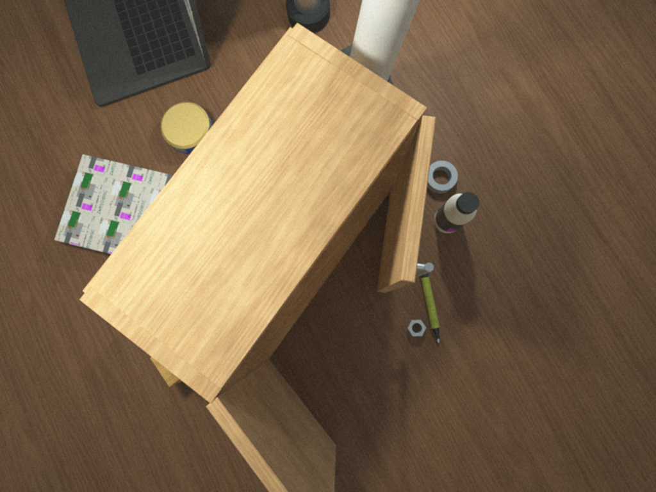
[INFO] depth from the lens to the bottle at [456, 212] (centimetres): 64
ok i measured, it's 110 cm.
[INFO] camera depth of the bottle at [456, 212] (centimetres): 110
